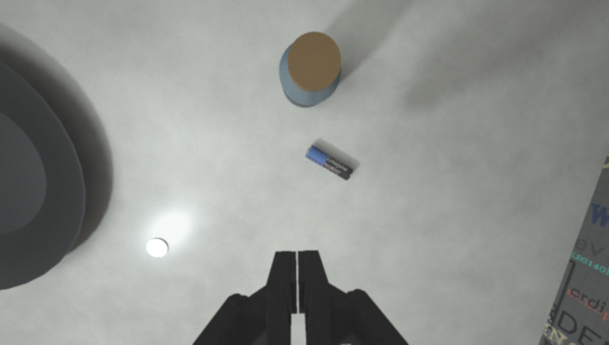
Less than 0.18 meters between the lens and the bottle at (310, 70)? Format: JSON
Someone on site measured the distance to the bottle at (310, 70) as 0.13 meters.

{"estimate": true}

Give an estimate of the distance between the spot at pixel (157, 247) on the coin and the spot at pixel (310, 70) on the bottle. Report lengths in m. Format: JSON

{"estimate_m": 0.25}

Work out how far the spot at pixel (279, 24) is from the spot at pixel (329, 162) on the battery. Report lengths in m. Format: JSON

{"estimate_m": 0.14}

